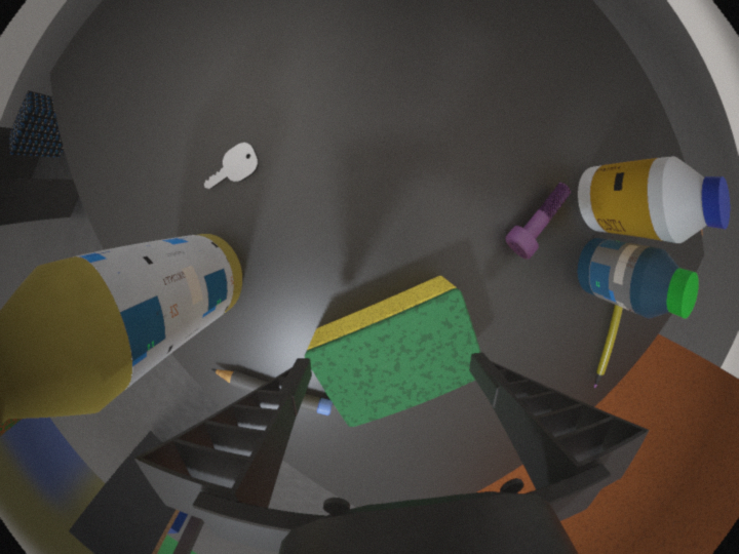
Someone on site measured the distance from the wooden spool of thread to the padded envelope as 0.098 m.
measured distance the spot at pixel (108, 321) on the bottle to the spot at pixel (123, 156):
0.203 m
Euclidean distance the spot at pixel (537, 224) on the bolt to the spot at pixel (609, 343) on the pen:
0.163 m
